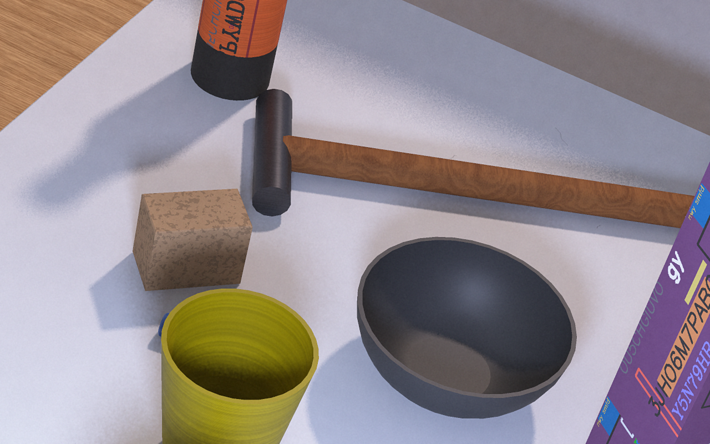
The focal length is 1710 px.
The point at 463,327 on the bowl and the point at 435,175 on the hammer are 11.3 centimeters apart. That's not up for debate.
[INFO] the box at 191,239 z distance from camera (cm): 88.6
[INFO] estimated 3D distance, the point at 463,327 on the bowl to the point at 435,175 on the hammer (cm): 11.3
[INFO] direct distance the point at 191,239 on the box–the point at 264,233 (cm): 7.8
